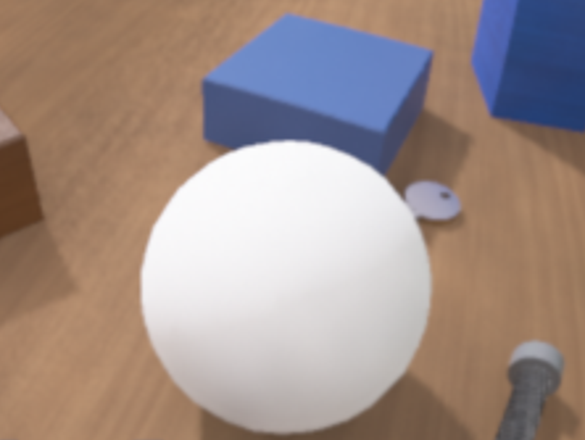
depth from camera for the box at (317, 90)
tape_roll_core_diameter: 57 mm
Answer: ~215 mm
